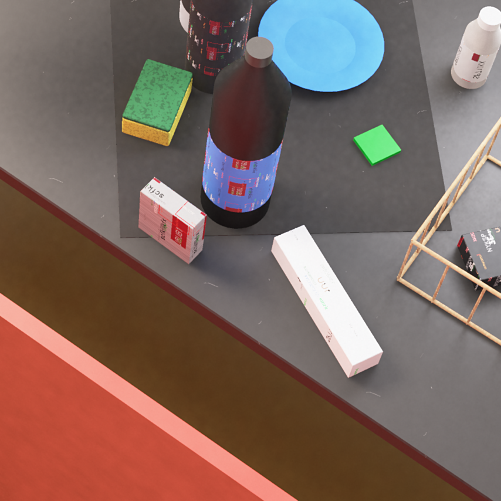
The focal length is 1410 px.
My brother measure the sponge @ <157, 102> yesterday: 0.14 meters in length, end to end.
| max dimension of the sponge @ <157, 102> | 0.14 meters |
